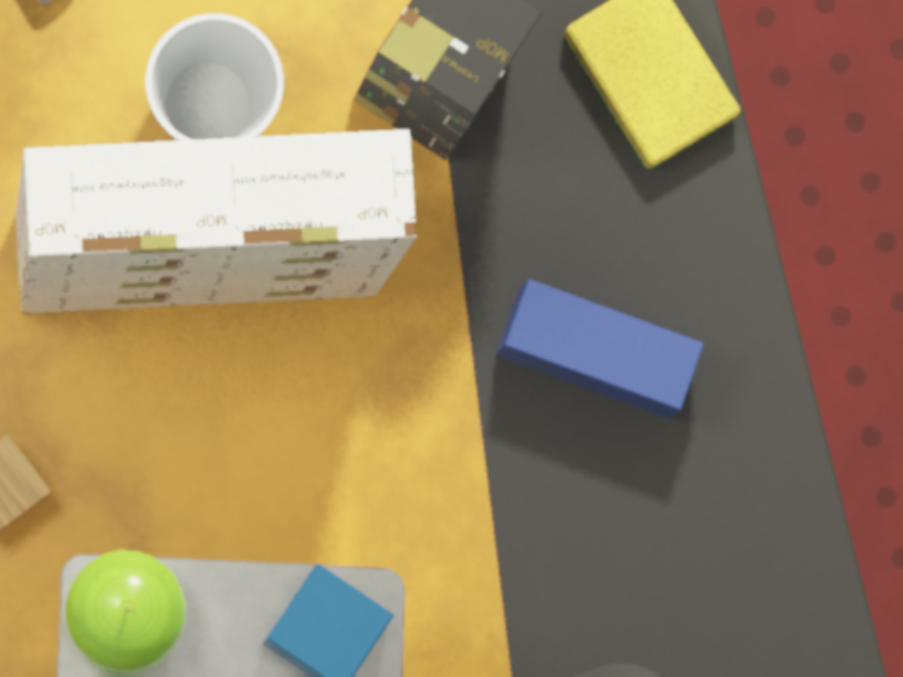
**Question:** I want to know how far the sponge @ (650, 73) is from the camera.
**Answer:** 3.49 m

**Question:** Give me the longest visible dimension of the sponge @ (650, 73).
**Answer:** 0.09 m

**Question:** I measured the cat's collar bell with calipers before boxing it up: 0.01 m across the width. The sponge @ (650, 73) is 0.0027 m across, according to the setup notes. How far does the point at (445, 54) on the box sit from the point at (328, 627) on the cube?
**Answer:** 0.32 m

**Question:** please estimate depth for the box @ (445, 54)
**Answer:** 3.33 m

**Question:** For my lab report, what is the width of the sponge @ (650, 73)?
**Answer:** 0.0027 m can't be right. It looks like about 0.06 m.

